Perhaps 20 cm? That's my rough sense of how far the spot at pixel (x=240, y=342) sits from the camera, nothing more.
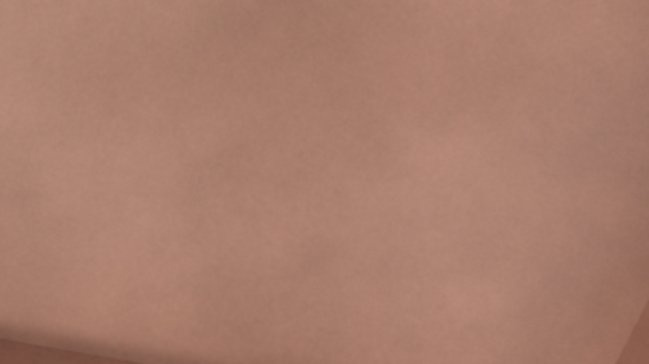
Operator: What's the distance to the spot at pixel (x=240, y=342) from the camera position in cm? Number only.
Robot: 23.7
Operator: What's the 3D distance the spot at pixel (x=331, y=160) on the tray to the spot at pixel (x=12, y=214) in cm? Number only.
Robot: 11.1
